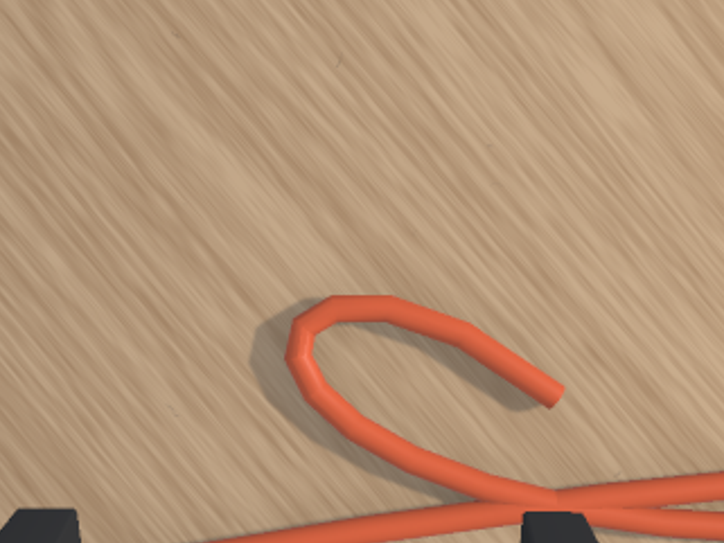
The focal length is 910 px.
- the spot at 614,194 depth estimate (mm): 193
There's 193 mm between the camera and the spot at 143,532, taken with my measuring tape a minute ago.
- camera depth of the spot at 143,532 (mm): 193
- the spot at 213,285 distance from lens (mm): 194
